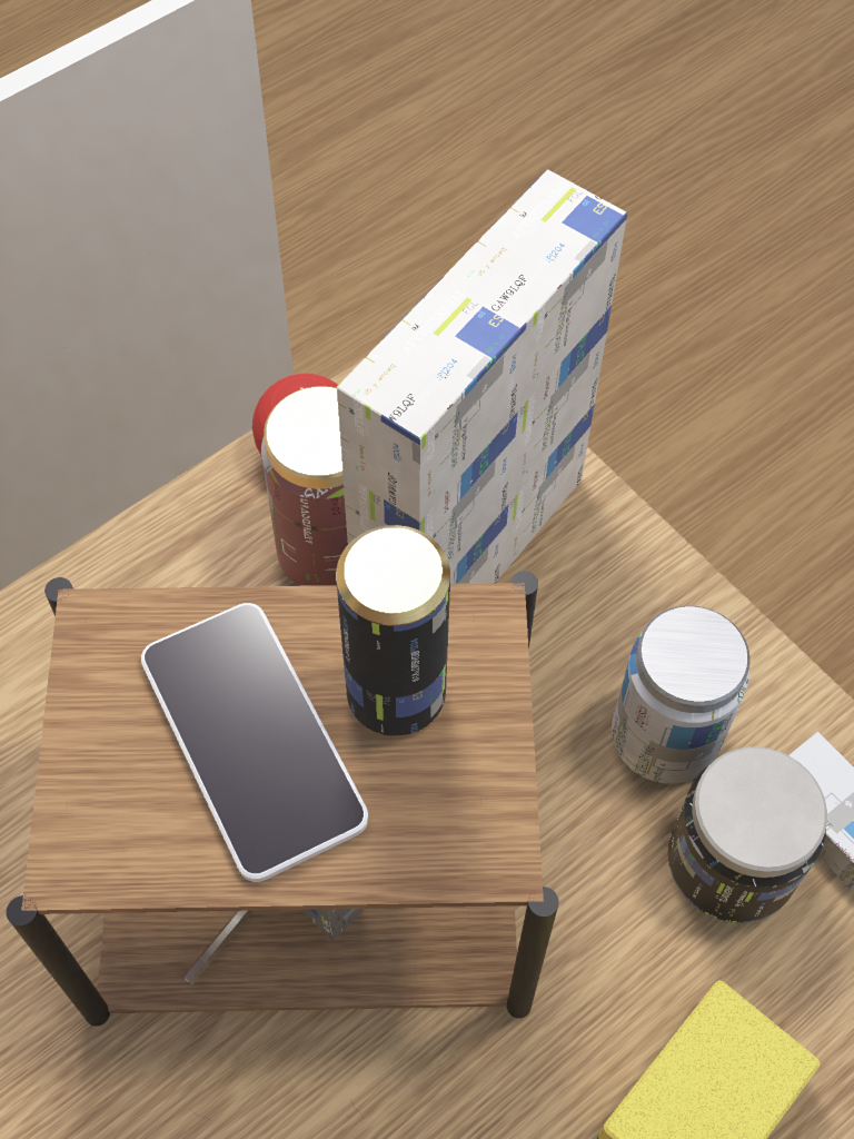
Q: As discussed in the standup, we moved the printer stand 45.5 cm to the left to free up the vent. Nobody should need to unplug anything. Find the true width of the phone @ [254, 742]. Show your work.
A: Depth ≈ 79.5 cm
Endpoints: (191, 770), (314, 710)
Size in the image = √((314 − 191)² + (770 − 710)²) = 137 px
Focal length ≈ 1520 px
Actual size = depth × size in the image / focal length = 79.5 × 137 / 1520 = 7.2 cm
